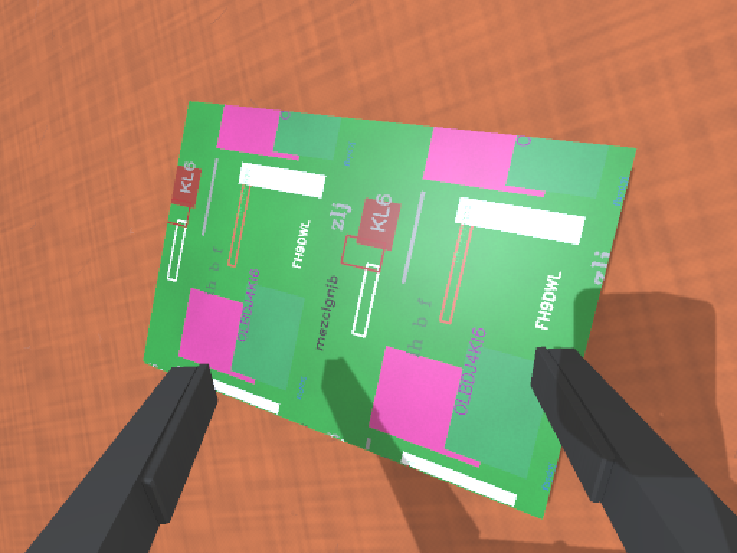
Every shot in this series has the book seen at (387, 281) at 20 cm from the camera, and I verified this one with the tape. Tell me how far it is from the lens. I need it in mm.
200 millimeters
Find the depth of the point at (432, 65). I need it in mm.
217 millimeters
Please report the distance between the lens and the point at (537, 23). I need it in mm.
200 millimeters
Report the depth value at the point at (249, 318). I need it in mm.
226 millimeters
